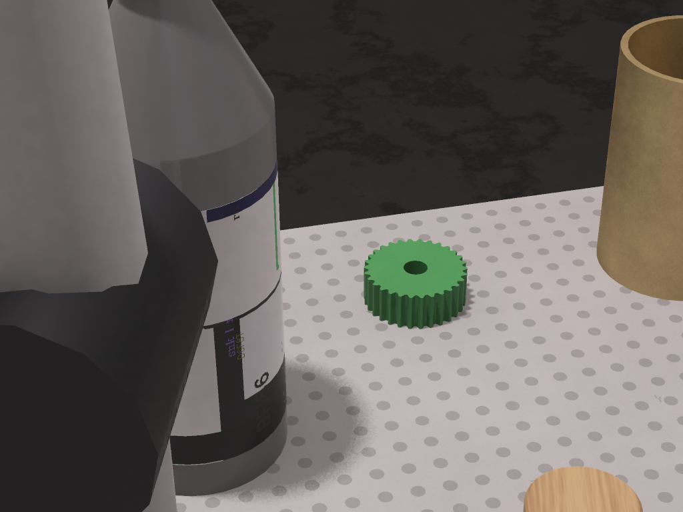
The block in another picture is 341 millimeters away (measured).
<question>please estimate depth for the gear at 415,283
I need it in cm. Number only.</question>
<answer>57.8</answer>
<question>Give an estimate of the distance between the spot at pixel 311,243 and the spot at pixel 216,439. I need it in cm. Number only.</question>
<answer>16.5</answer>
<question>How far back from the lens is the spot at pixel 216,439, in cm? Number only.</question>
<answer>48.5</answer>
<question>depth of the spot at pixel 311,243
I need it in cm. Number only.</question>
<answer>63.1</answer>
